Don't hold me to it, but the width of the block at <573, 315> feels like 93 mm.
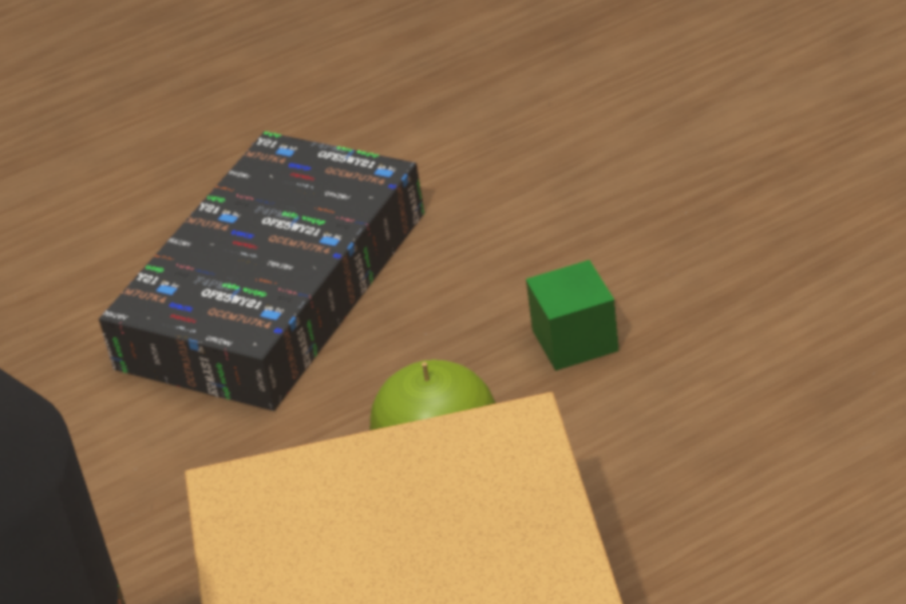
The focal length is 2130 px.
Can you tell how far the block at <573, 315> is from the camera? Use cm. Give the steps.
True size ~ 4.7 cm
Opposite edges: (531, 327), (613, 302)
Size in pixels = sqrt((613 - 531)**2 + (327 - 302)**2) = 86 px
Depth = focal length * true size / size in pixels = 2130 * 4.7 / 86 = 116.4 cm
